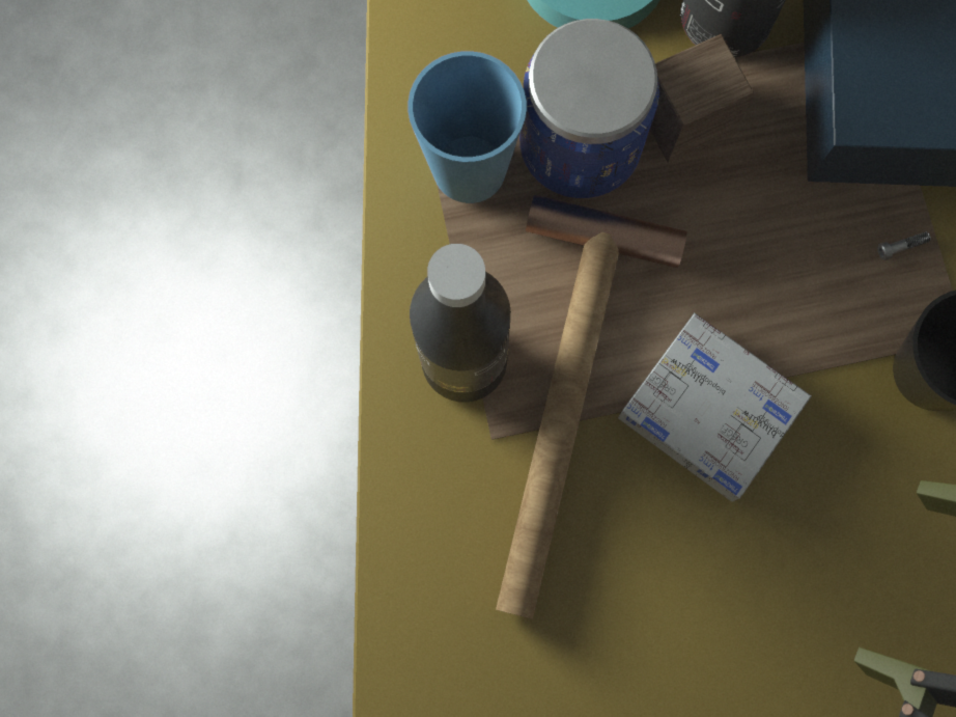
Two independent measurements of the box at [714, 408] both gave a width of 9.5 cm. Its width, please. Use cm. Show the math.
Real size ≈ 9.5 cm (your figure)
No estimate is needed, so the answer is 9.5 cm.
